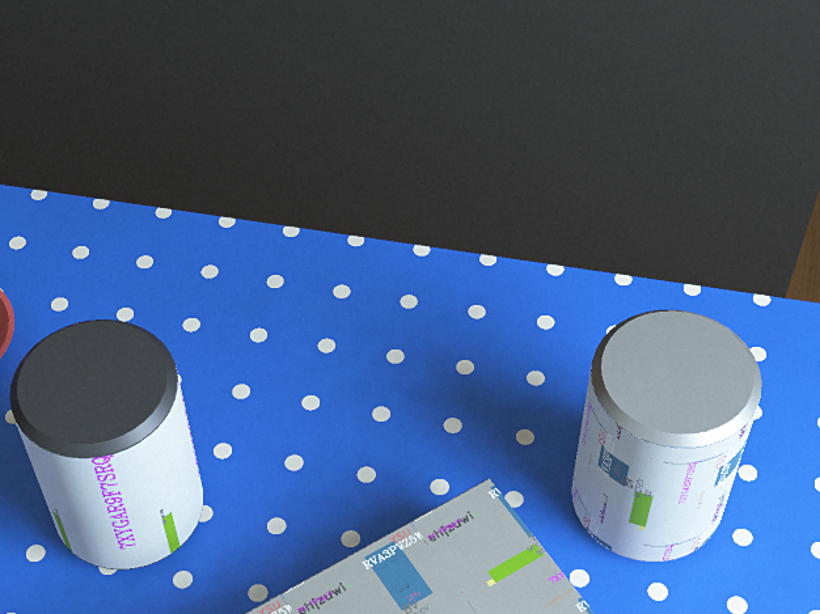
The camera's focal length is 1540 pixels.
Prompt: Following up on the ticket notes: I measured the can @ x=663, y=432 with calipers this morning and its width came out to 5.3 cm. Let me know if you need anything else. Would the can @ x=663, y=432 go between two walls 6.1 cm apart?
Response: Yep.

